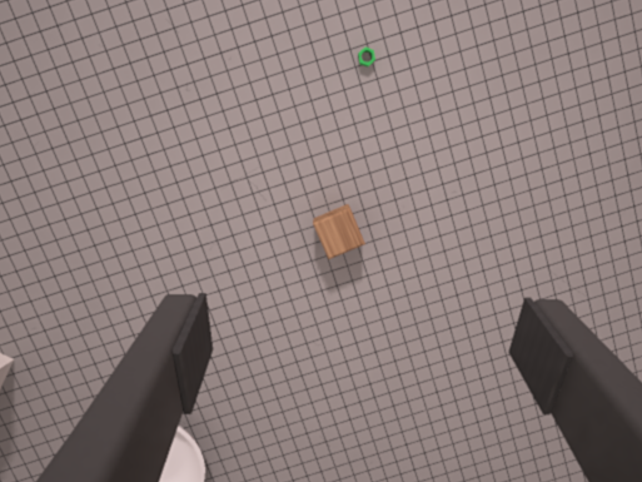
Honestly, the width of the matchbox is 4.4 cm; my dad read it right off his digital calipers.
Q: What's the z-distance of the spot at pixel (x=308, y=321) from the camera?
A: 28.3 cm
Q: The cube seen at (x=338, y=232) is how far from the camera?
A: 24.6 cm
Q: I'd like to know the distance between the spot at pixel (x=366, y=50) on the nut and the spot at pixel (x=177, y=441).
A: 29 cm
